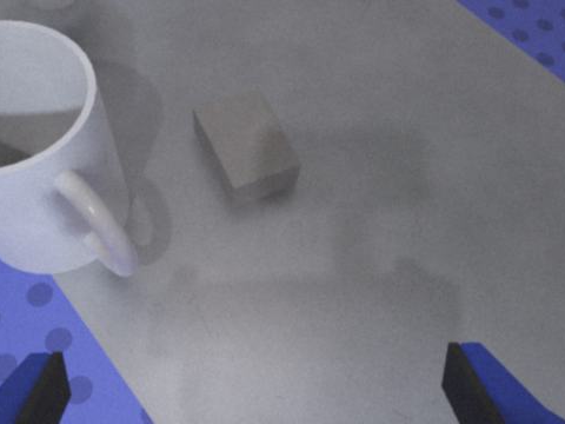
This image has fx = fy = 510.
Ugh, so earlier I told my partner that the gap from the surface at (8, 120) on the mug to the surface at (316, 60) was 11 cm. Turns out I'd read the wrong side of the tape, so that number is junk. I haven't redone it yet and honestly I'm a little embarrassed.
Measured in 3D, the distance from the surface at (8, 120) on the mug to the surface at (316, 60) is 20 cm.
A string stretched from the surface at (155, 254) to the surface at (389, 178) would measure 15 cm.
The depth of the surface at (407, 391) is 25 cm.
